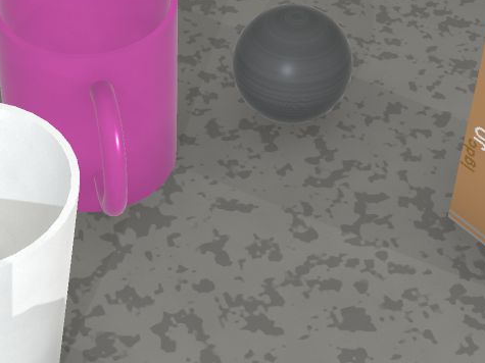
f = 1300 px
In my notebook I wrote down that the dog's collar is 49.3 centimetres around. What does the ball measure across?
That'd be about 5.6 centimetres.
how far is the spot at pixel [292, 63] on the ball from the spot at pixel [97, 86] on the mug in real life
They're about 10.6 centimetres apart.
